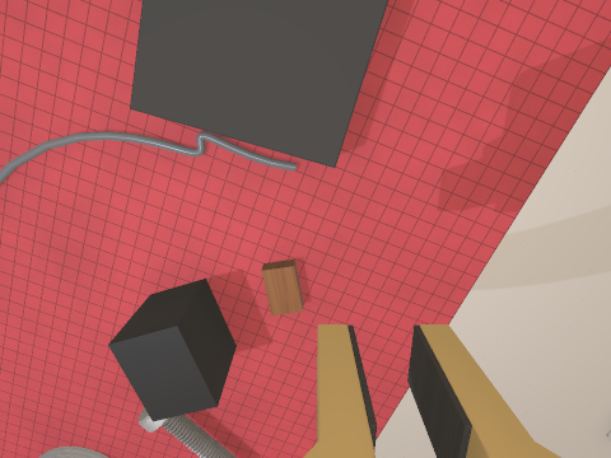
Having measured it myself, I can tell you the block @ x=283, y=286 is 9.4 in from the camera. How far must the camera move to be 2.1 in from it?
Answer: 7.3 in
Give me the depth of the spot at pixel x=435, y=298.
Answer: 9.9 in
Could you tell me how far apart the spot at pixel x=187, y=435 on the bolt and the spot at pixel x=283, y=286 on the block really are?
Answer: 5.6 in
